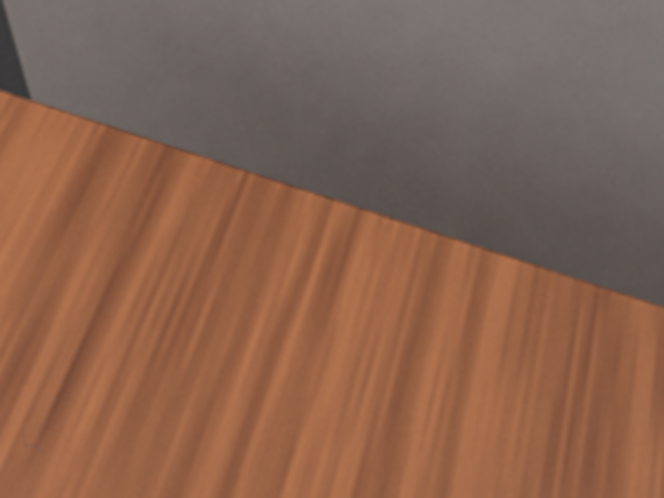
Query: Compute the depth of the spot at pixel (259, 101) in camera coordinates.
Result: 45.7 cm
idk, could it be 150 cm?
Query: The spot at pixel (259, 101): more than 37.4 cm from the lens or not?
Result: yes
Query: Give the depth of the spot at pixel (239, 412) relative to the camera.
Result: 24.4 cm
